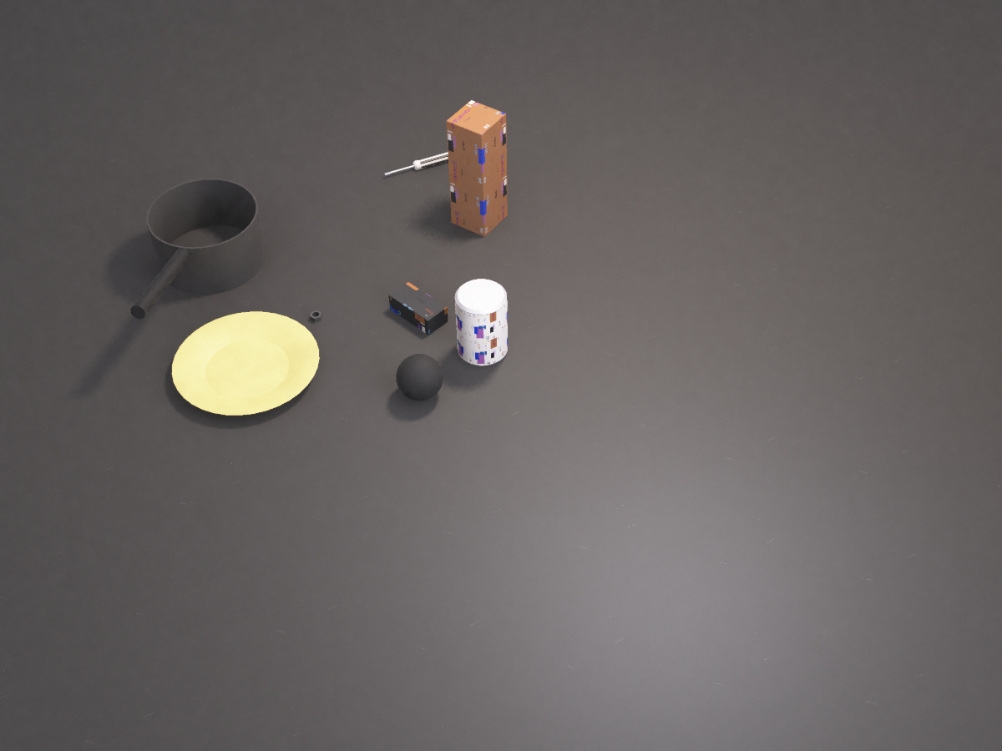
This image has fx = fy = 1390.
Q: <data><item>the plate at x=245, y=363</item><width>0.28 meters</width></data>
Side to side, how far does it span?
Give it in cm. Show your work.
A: Real size = 28.0 cm (from the question)
Answer: 28.0 cm
